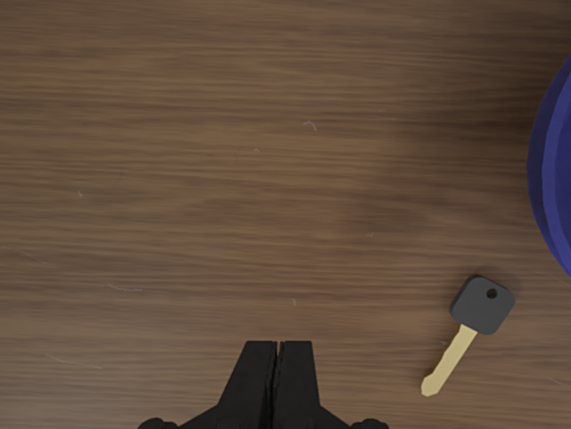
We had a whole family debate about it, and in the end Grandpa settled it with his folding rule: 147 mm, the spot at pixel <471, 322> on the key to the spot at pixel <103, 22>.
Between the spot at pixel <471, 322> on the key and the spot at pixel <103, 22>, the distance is 147 mm.
